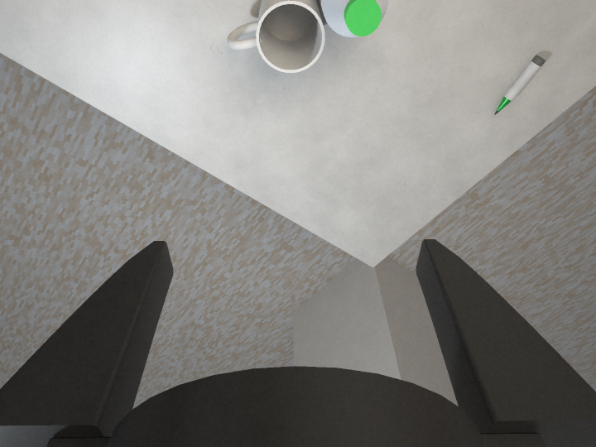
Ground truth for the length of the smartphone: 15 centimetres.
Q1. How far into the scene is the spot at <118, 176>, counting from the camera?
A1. 154.3 centimetres

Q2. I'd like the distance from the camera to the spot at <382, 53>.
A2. 54.2 centimetres

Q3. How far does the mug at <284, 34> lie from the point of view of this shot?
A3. 52 centimetres

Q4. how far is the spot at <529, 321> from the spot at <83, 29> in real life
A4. 231.1 centimetres

